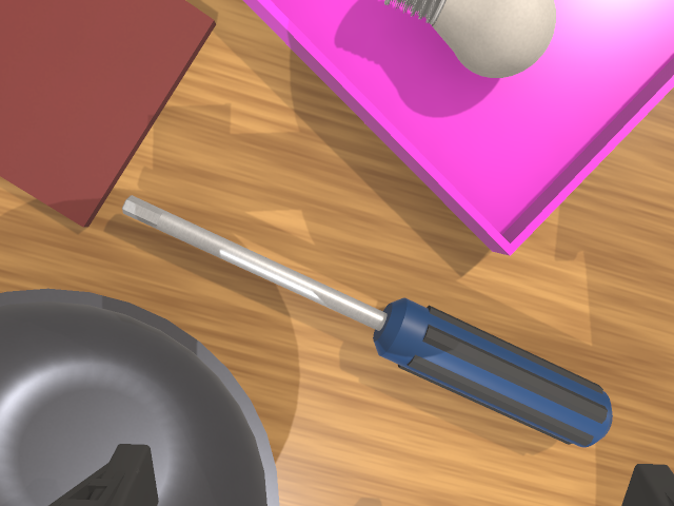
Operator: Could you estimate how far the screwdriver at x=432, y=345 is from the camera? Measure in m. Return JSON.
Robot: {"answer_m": 0.148}
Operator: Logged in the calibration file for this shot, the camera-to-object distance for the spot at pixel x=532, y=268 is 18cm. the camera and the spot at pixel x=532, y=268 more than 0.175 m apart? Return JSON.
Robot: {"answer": true}
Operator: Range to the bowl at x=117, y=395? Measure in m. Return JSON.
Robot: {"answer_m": 0.169}
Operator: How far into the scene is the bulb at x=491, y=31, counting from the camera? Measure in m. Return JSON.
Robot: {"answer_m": 0.143}
